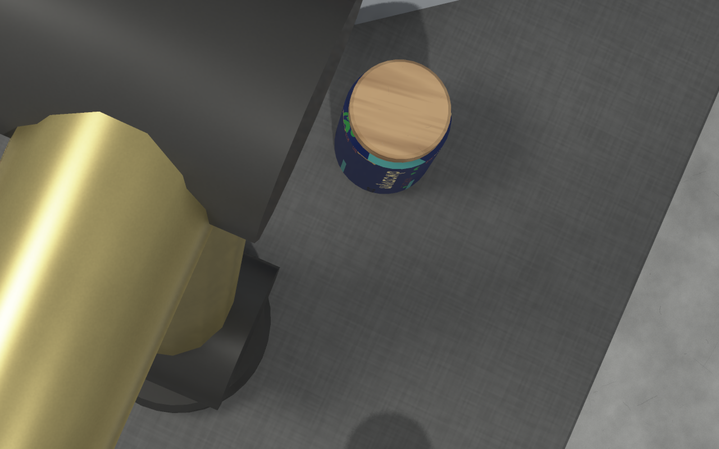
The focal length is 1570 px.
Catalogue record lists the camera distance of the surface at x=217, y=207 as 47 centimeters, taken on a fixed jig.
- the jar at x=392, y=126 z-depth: 92.2 centimeters
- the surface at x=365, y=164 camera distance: 95.4 centimeters
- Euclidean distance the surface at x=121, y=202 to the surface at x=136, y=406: 56.4 centimeters
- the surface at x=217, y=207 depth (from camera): 47 centimeters
